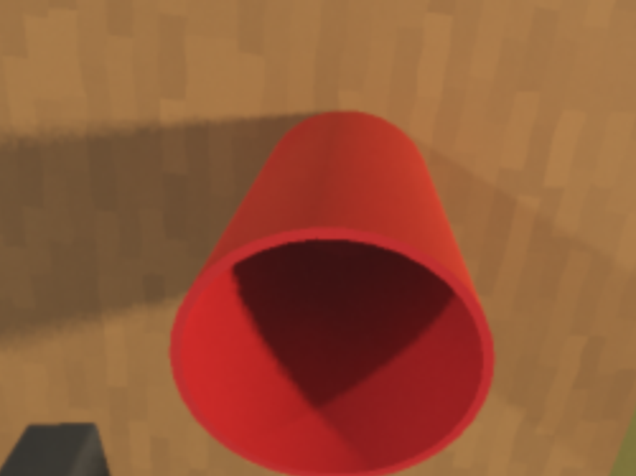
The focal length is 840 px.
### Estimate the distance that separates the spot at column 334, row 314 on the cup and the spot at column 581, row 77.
around 11.9 cm

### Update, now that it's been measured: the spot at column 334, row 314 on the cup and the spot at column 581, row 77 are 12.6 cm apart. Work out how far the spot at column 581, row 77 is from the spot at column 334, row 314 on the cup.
12.6 cm

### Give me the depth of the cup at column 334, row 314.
around 31.6 cm

